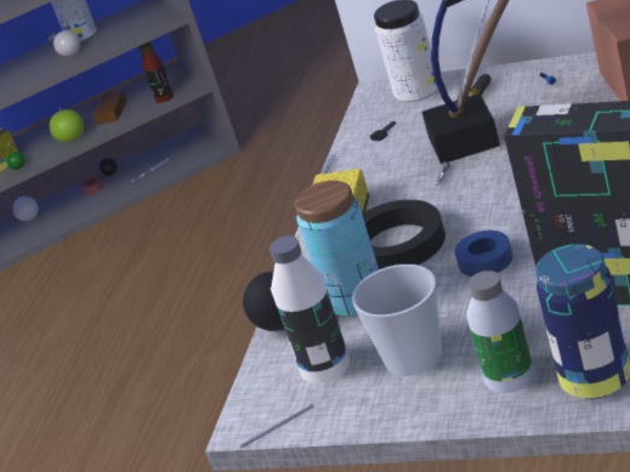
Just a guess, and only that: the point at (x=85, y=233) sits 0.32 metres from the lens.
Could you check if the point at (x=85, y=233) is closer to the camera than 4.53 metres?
yes
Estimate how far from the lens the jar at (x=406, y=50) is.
2.01 metres
